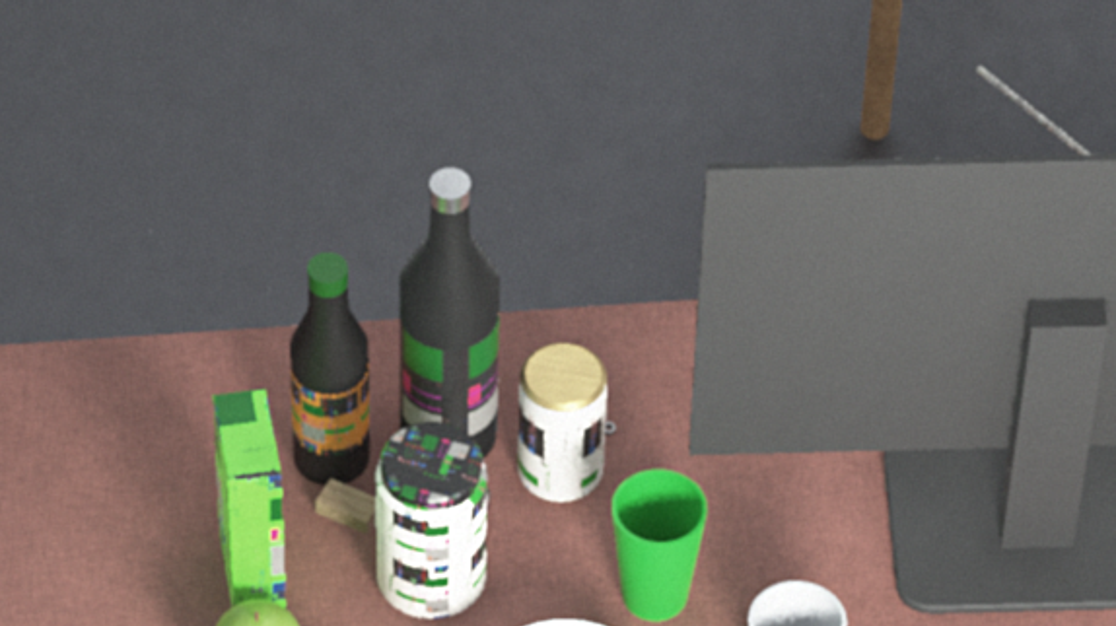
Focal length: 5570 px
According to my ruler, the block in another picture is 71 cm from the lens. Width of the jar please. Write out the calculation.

Depth ≈ 416.8 cm
Edges: (378, 520), (485, 520)
Apparent size = 485 − 378 = 107 px
Physical size = depth × apparent size ÷ focal length = 416.8 × 107 ÷ 5570 = 8.0 cm
